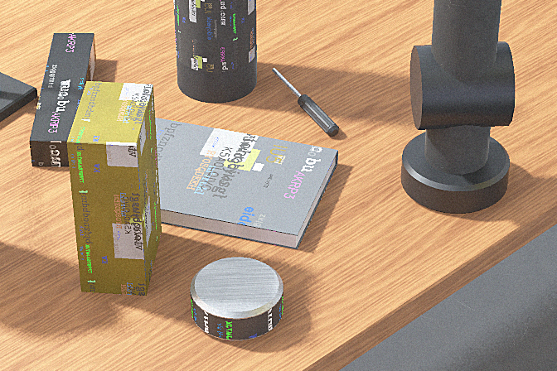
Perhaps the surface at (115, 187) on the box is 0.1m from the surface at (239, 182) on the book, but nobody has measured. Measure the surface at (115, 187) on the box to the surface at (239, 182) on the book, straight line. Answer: The direct distance between the surface at (115, 187) on the box and the surface at (239, 182) on the book works out to 0.21m.
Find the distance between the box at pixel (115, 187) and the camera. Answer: The box at pixel (115, 187) sits 1.52m from the camera.
